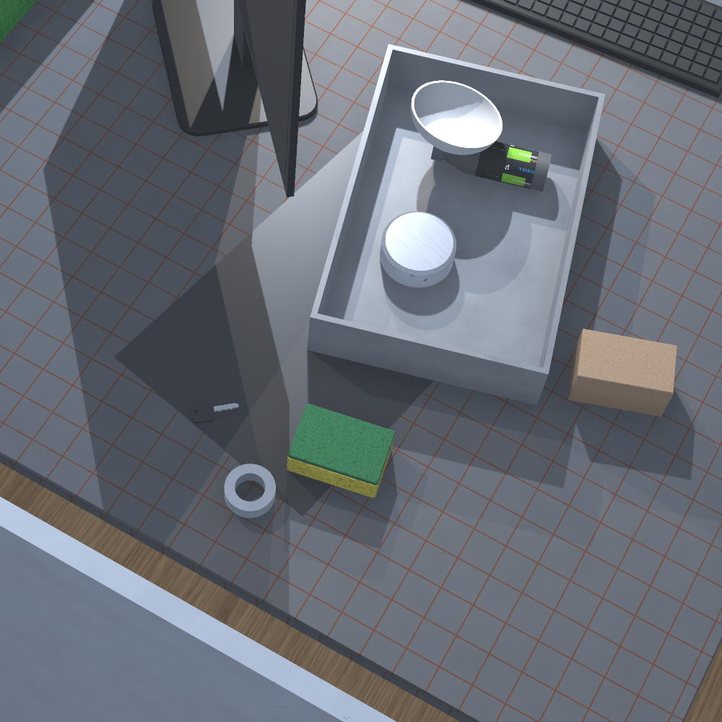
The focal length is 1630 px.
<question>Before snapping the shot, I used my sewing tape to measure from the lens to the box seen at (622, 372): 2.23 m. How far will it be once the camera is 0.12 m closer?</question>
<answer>2.11 m.</answer>
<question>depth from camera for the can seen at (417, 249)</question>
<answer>2.33 m.</answer>
